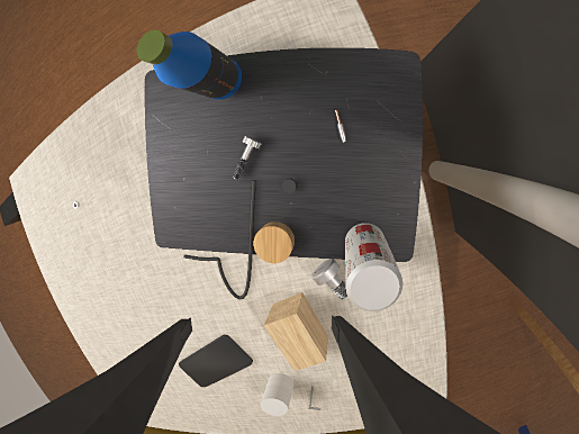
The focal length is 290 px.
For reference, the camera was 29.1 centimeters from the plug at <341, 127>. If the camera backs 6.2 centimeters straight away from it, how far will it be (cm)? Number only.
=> 35.3
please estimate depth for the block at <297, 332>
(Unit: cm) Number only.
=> 30.8
